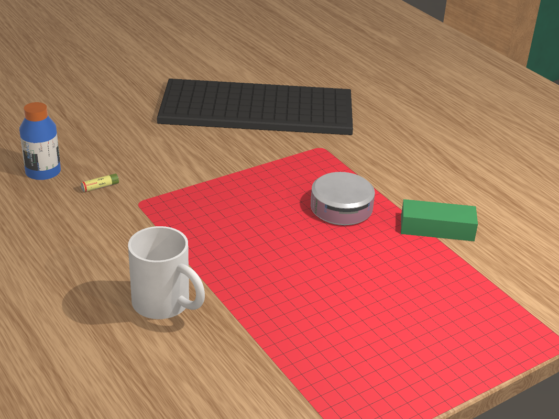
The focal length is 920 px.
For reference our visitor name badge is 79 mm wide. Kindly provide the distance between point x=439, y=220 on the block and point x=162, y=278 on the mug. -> Roughly 383 mm.
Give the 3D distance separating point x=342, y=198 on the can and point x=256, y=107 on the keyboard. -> Roughly 299 mm.
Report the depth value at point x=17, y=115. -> Roughly 1422 mm.
